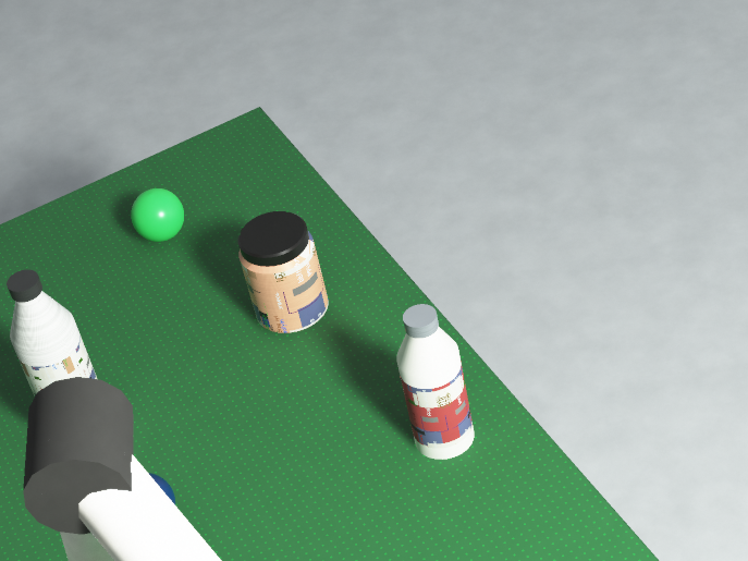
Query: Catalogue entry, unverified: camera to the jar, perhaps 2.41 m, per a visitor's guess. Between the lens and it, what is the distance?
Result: About 1.83 m
